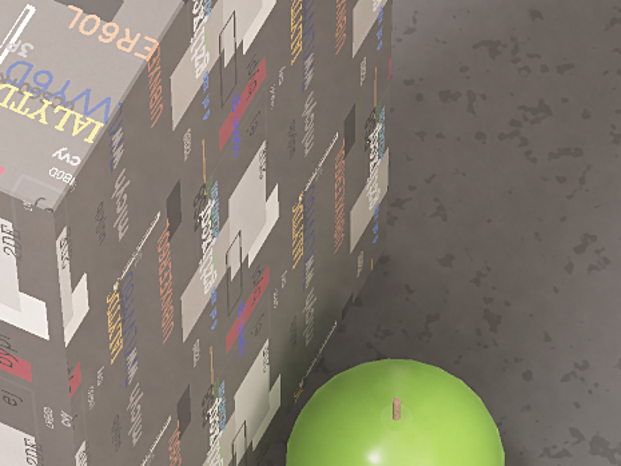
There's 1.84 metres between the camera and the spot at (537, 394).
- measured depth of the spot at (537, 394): 1.84 metres.
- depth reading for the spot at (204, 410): 1.71 metres.
